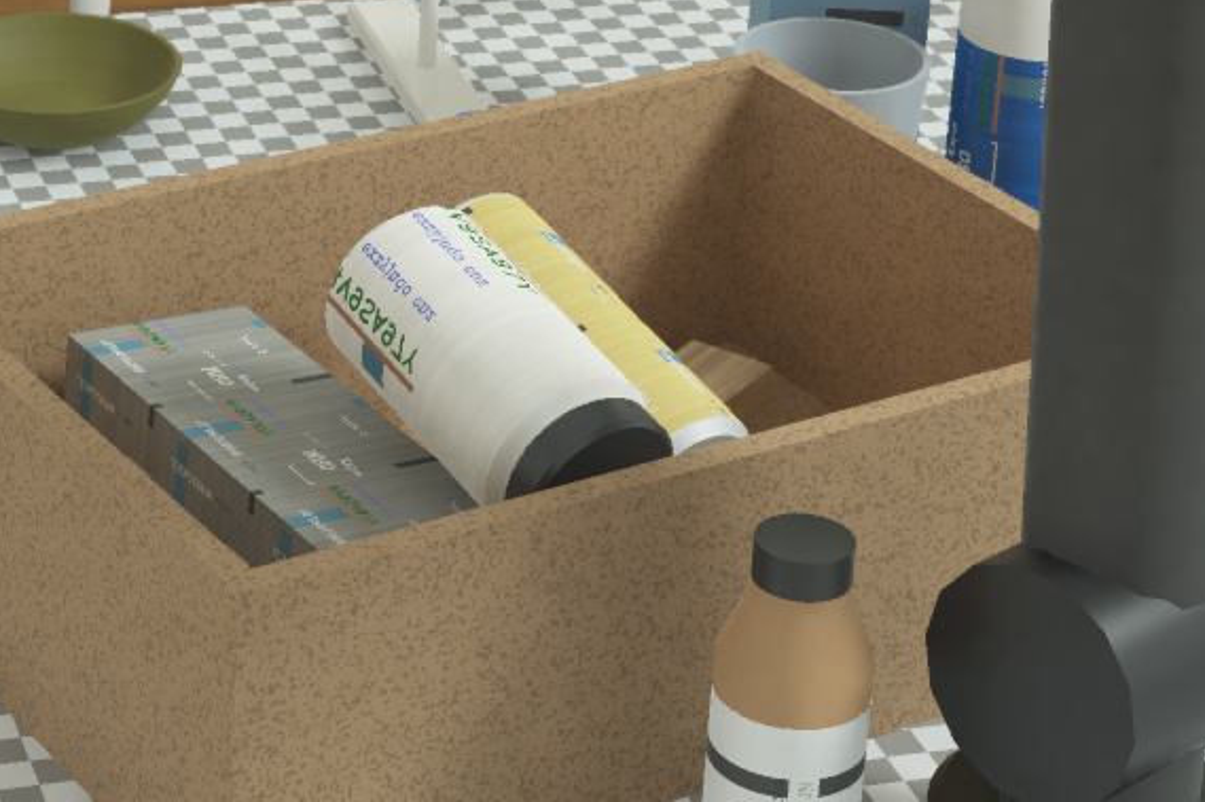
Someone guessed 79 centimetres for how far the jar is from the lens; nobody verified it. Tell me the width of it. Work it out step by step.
Depth ≈ 130.4 cm
Edge pixels: (417, 436), (558, 308)
Size in the image = √((558 - 417)² + (436 - 308)²) = 190 px
Focal length ≈ 4120 px
True size = depth × size in the image / focal length = 130.4 × 190 / 4120 = 6.0 cm
